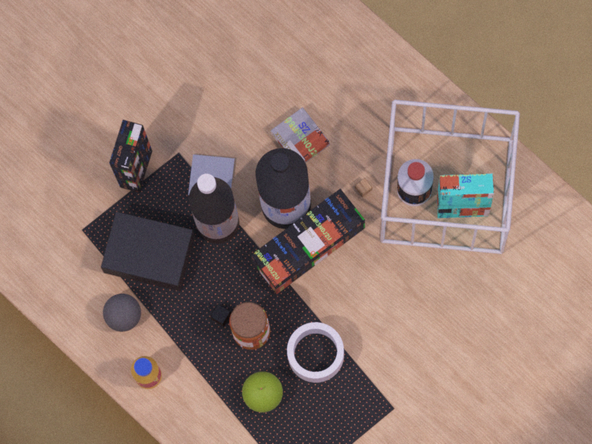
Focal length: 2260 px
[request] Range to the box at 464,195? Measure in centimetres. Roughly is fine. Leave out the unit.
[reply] 383
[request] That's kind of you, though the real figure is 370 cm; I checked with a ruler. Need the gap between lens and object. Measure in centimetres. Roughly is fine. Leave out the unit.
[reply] 370
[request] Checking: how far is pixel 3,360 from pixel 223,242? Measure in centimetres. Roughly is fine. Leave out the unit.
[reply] 76
